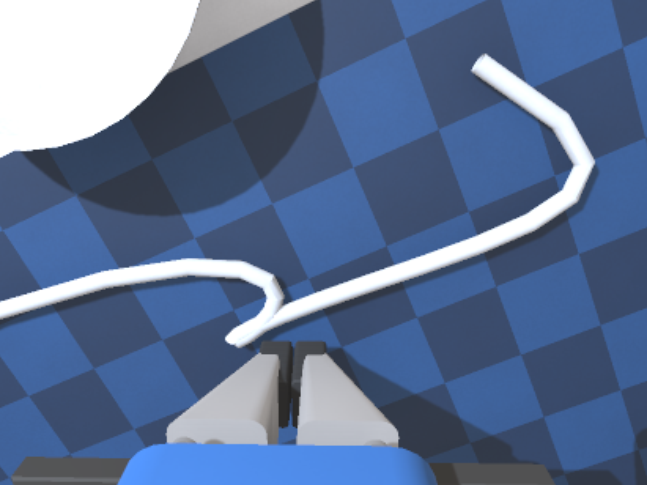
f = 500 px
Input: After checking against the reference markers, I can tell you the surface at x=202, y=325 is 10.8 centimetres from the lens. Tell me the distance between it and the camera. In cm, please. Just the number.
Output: 10.8
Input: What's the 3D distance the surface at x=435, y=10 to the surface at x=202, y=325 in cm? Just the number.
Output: 7.8
